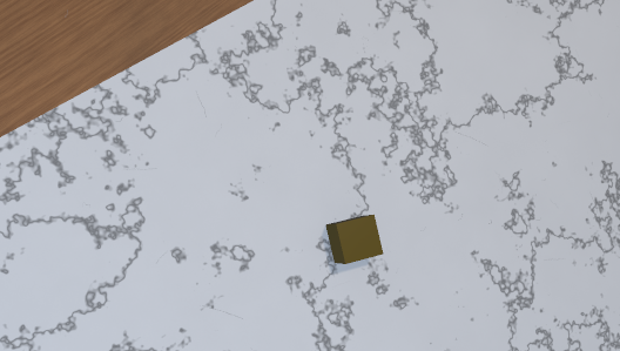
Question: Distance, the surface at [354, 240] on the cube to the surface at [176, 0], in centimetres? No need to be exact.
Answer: 17 cm.

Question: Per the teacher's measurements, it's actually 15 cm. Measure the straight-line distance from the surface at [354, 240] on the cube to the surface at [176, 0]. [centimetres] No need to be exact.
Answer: 15 cm.

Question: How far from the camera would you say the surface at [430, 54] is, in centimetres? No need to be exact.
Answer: 39 cm.

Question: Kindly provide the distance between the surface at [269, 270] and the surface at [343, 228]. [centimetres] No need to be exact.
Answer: 4 cm.

